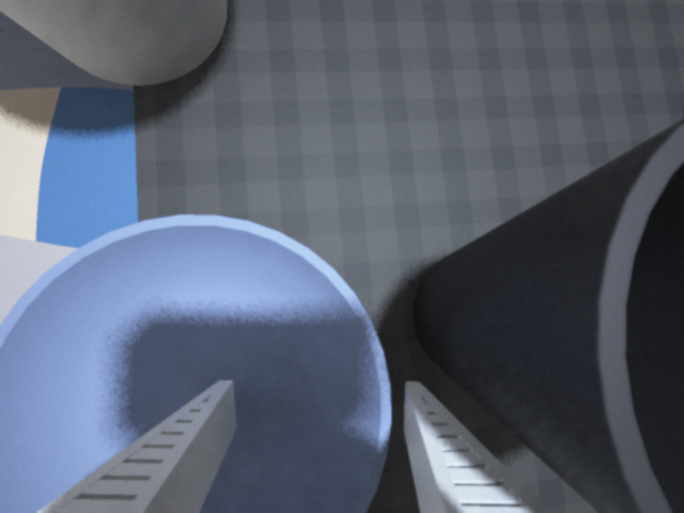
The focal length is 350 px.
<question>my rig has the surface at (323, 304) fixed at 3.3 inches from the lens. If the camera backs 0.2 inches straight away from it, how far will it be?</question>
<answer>3.5 inches</answer>
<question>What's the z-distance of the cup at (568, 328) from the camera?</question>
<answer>1.2 inches</answer>
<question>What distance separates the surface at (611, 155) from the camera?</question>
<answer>4.3 inches</answer>
